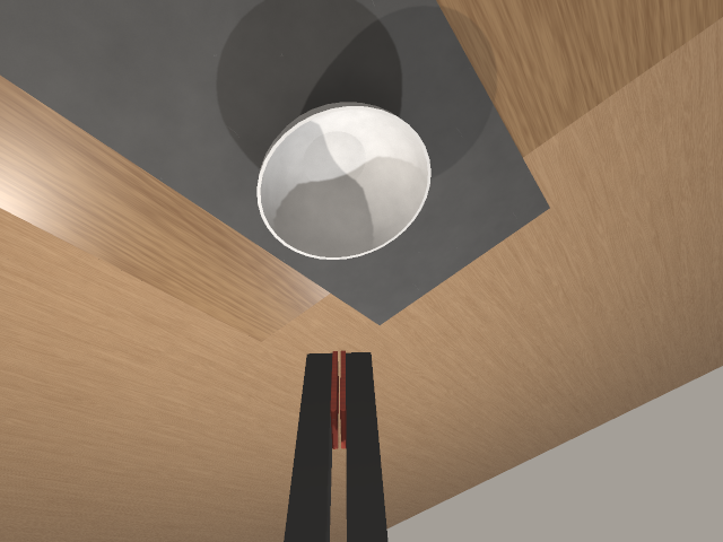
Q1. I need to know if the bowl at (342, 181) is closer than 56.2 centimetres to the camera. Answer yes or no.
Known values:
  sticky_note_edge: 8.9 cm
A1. Yes.

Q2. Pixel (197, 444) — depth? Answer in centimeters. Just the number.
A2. 249.5

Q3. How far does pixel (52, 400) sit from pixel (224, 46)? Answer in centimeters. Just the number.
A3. 218.2

